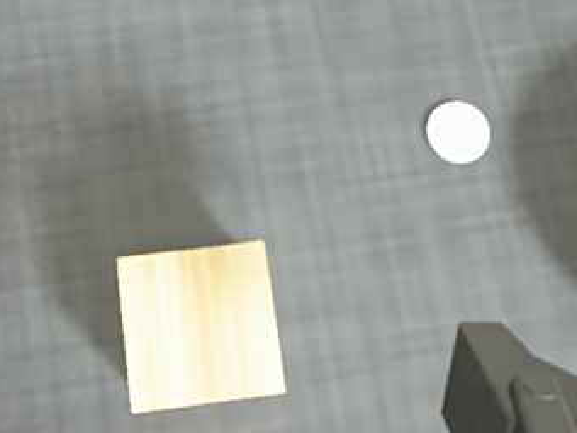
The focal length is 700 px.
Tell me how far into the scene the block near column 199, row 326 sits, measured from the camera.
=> roughly 163 millimetres
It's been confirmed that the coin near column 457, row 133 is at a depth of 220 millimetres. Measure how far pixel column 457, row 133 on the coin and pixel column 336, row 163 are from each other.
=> roughly 38 millimetres
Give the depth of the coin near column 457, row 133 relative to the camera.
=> 220 millimetres
